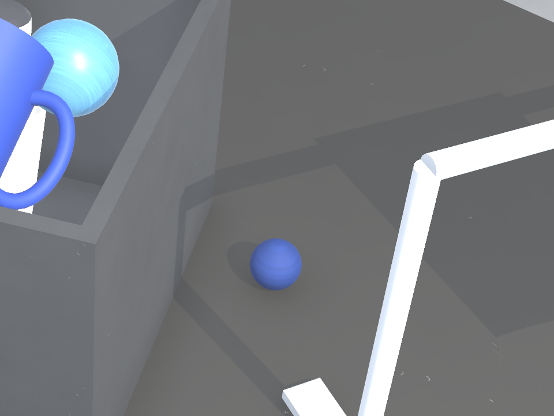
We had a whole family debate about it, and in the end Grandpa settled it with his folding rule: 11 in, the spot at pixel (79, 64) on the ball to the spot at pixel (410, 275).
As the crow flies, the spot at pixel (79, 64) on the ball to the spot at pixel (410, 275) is 11 in.
